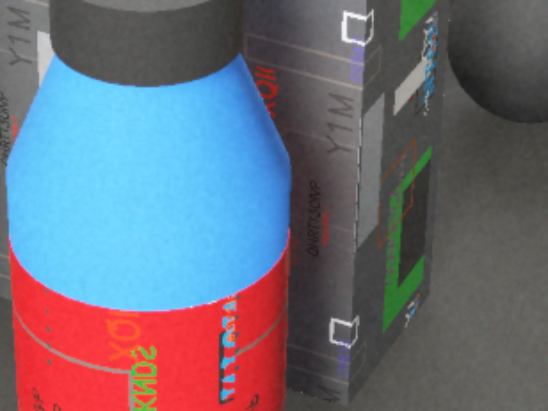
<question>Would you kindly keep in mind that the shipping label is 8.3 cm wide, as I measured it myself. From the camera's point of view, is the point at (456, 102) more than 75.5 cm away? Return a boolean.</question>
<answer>False</answer>
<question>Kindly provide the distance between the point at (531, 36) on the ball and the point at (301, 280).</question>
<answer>Roughly 10.5 cm.</answer>
